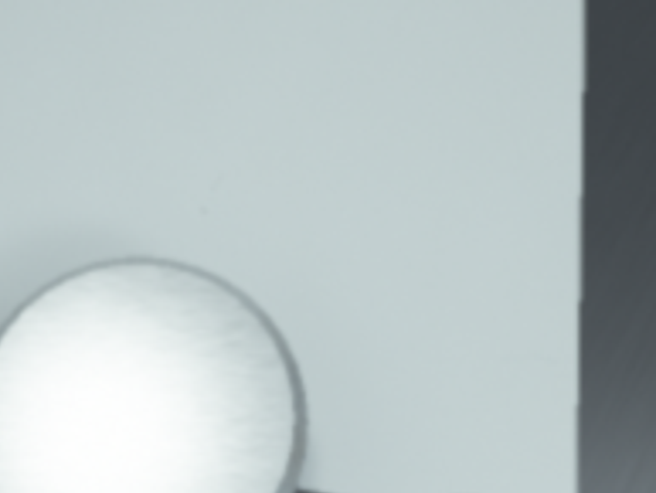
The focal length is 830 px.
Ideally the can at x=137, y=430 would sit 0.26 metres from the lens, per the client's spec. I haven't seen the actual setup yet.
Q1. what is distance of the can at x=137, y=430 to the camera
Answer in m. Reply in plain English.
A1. Close to 0.191 metres.

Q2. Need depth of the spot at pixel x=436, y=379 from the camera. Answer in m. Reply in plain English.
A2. 0.245 metres or so.

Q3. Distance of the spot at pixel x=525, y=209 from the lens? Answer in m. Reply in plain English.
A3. Maybe 0.273 metres.

